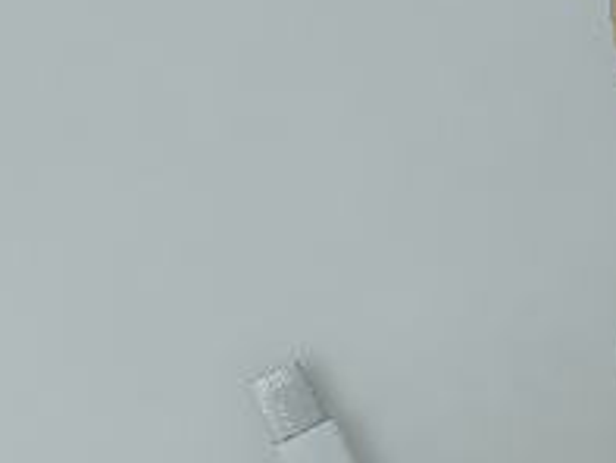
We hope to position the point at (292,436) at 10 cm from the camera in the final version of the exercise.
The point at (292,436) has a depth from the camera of 23 cm.
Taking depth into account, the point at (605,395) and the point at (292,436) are 8 cm apart.
